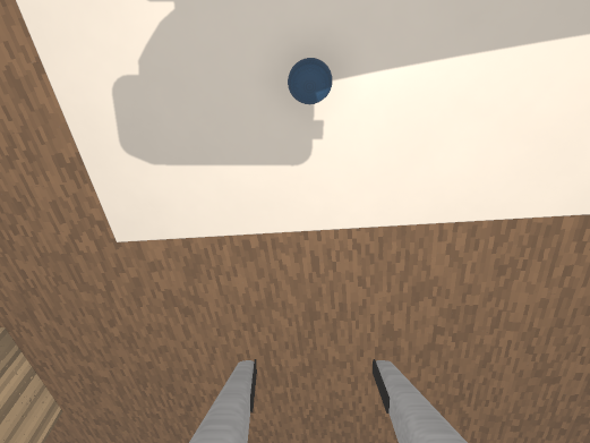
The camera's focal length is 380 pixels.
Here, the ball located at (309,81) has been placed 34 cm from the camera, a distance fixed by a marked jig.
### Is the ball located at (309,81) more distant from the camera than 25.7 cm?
Yes

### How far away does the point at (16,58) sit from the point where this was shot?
Around 119.4 cm

